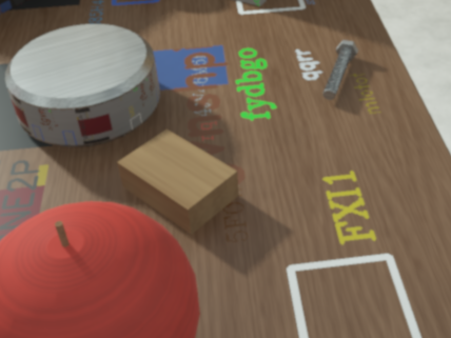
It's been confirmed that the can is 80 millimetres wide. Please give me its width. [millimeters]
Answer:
80
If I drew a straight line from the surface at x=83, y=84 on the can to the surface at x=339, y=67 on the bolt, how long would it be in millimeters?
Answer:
156
